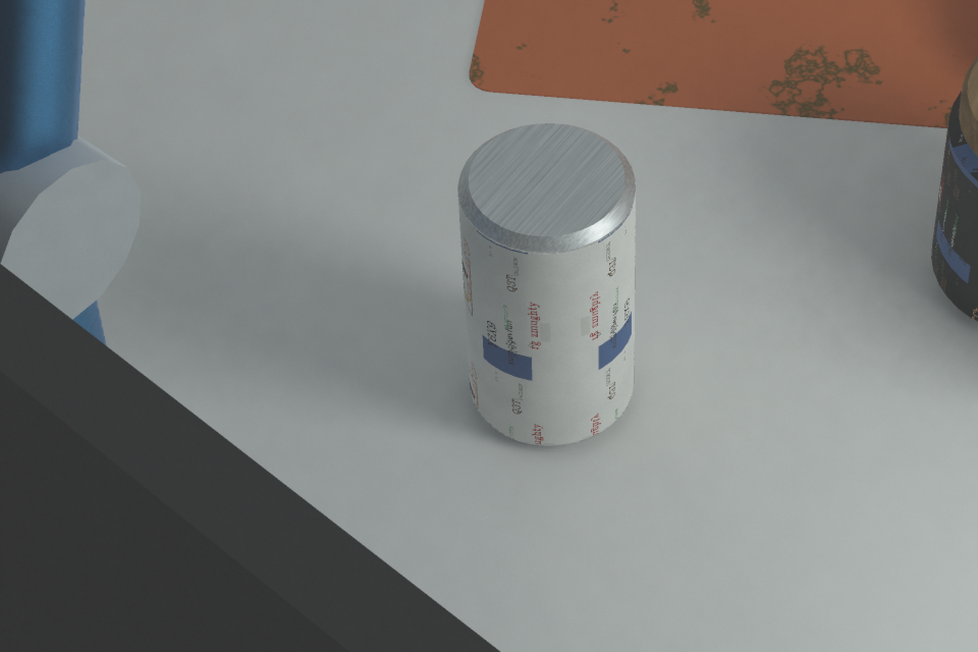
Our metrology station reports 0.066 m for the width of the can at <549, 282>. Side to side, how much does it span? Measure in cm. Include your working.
Real size ≈ 6.6 cm (from the question)
There's nothing to calculate: the width is 6.6 cm.
